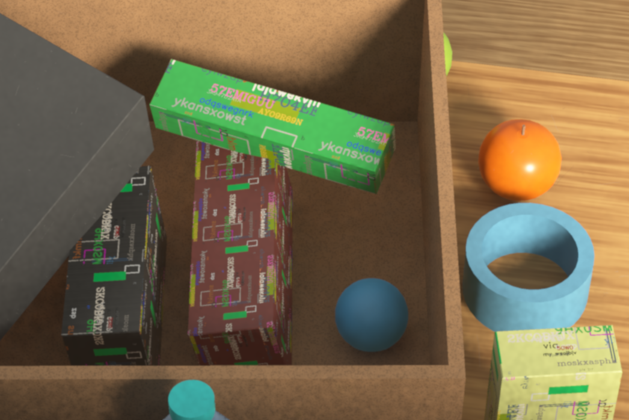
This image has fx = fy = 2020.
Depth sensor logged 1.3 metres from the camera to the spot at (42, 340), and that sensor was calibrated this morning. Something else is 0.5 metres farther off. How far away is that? 1.8 metres
